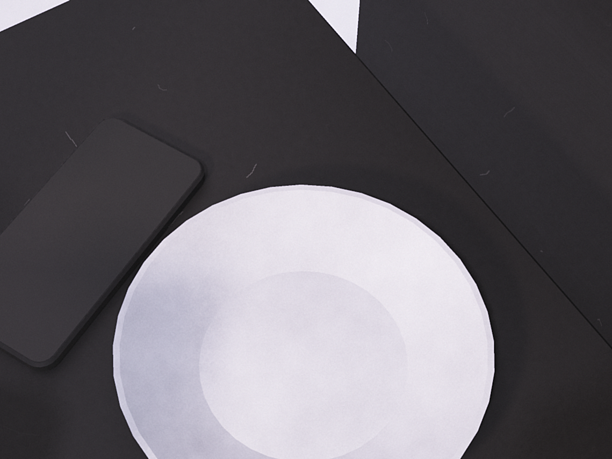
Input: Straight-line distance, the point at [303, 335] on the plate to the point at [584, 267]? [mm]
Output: 284 mm.
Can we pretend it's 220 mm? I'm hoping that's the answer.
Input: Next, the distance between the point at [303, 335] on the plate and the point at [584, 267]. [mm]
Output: 284 mm.
